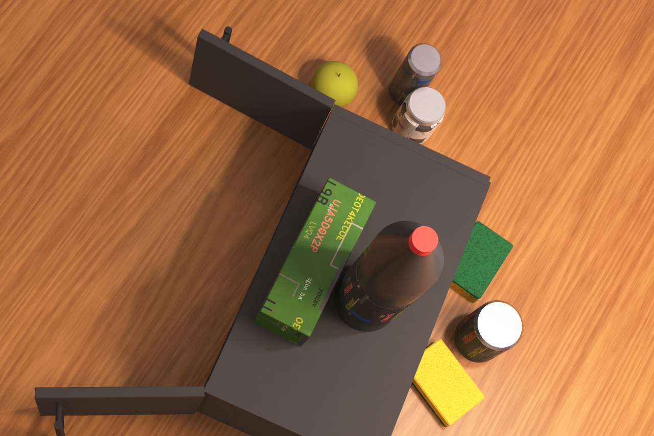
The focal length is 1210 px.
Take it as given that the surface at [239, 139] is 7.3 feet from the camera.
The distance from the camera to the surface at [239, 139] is 7.3 feet.
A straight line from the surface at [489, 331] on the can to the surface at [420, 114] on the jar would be 1.3 feet long.
